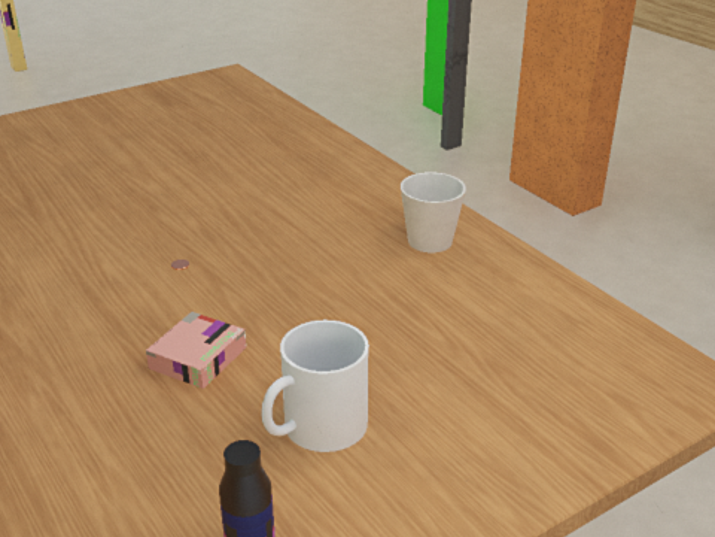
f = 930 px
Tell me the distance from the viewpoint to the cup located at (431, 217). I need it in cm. 122.3 cm
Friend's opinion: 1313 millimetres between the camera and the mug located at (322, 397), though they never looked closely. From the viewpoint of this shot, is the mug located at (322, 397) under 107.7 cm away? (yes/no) Yes
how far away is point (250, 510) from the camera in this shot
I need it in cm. 75.8 cm
